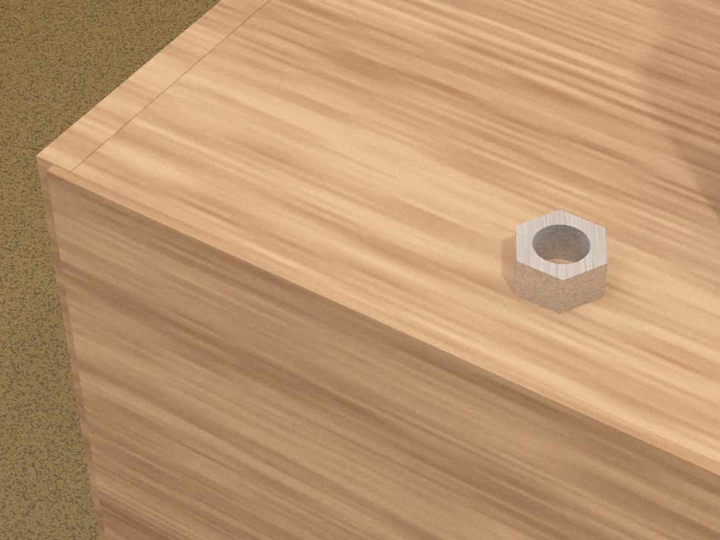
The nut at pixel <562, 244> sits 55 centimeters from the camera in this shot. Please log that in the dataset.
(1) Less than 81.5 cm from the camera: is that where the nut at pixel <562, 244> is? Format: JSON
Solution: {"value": true}
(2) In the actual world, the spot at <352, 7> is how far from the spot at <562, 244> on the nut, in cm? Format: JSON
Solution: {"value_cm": 13.9}
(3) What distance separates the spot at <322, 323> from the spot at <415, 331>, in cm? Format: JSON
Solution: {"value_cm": 3.2}
